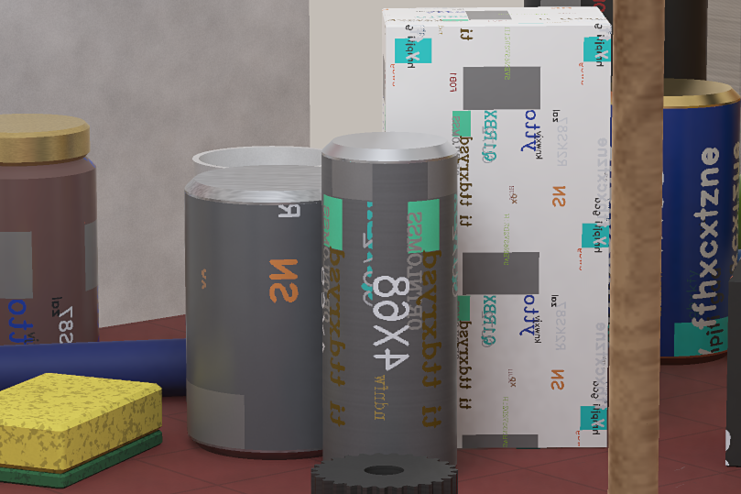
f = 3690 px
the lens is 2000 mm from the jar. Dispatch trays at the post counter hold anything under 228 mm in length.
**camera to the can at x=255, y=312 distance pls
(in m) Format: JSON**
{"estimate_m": 1.81}

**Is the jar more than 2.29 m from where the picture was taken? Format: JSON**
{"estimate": false}

